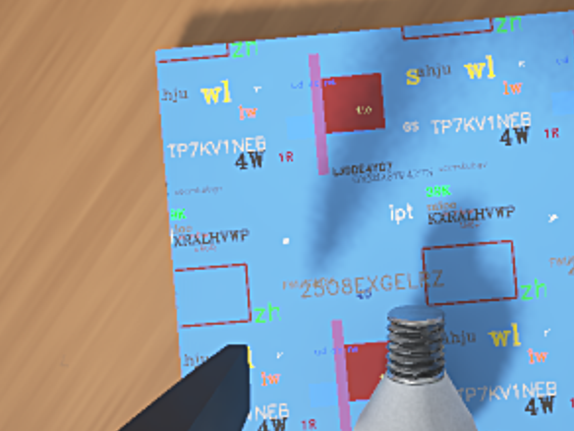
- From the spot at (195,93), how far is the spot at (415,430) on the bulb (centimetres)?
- approximately 10 centimetres
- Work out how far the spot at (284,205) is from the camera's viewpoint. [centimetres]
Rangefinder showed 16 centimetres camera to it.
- 16 centimetres
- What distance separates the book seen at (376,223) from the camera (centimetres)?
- approximately 15 centimetres
